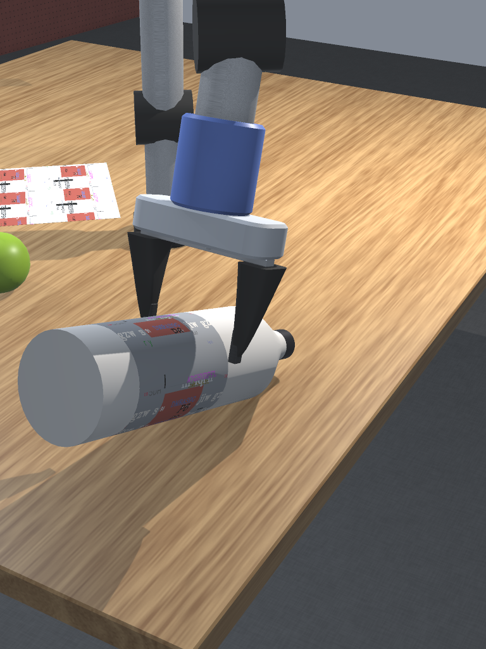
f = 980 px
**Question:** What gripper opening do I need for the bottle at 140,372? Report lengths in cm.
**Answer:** 8.5 centimetres

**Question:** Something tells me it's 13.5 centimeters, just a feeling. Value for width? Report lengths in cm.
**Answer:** 8.5 centimetres

